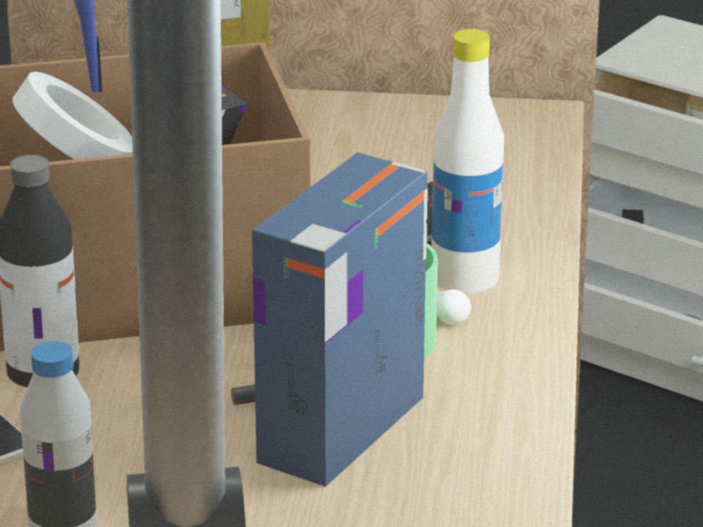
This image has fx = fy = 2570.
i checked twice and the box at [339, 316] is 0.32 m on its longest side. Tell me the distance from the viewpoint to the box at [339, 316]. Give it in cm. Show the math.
Physical span = 32.0 cm (your figure)
Edge pixels: (334, 478), (340, 165)
Span in pixels = sqrt((340 - 334)**2 + (478 - 165)**2) = 313 px
Depth = focal length * physical span / span in pixels = 2570 * 32.0 / 313 = 262.7 cm
